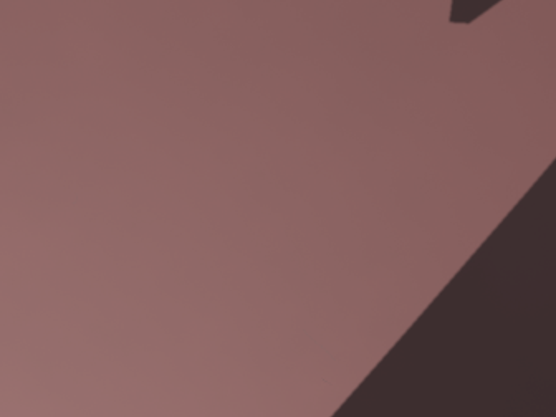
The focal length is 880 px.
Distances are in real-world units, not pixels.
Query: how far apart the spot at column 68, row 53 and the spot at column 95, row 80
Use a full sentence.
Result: A string stretched from the spot at column 68, row 53 to the spot at column 95, row 80 would measure 1.2 cm.
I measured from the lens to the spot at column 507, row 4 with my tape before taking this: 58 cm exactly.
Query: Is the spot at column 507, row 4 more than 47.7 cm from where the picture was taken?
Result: yes
